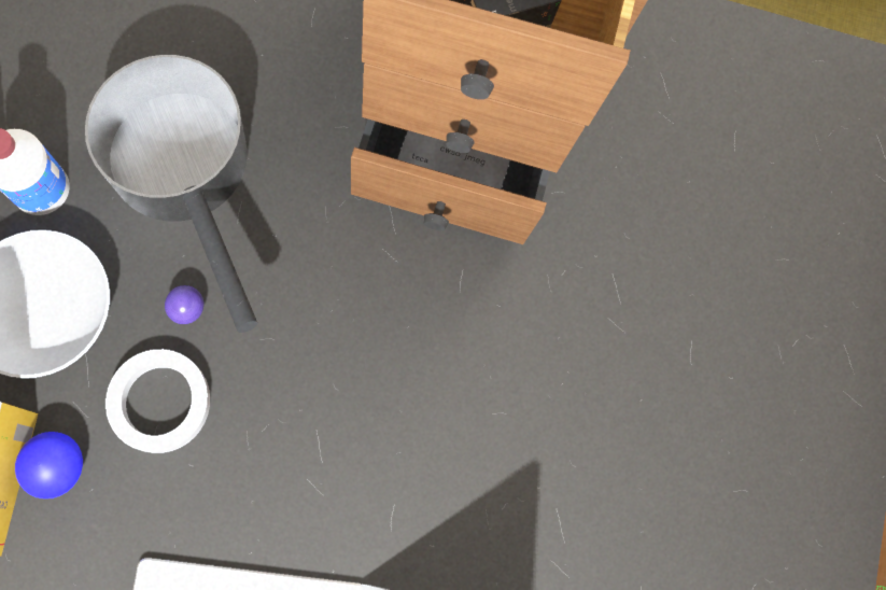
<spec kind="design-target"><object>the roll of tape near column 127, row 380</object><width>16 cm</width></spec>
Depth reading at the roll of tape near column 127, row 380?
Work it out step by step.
Actual size ≈ 10.6 cm
Endpoints: (121, 438), (194, 365)
Size in the image = √((194 - 121)² + (438 - 365)²) = 103 px
Focal length ≈ 940 px
Depth = focal length · actual size / size in the image = 940 · 10.6 / 103 = 96.7 cm
